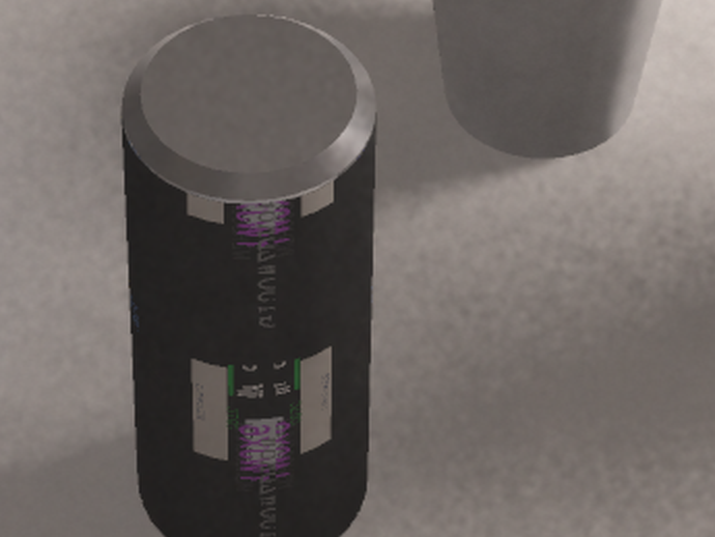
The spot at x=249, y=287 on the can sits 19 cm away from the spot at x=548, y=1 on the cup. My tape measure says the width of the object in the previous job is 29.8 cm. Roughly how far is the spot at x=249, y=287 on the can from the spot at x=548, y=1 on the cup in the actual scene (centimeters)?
19 cm
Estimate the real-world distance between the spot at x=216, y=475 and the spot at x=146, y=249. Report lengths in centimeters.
8.7 cm
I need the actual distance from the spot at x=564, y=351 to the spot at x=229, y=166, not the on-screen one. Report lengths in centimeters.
21.8 cm
